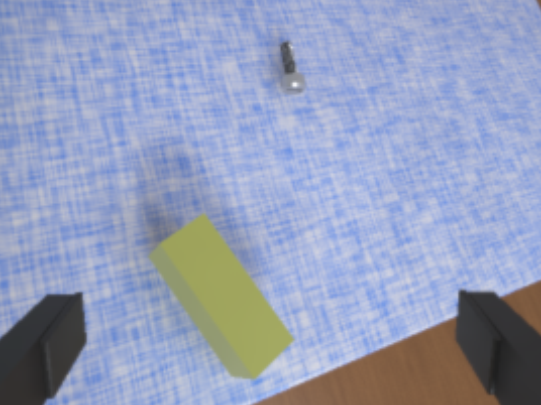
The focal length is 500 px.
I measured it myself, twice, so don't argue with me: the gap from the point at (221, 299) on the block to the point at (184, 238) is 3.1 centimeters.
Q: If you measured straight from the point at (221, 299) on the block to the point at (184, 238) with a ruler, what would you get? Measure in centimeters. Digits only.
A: 3.1
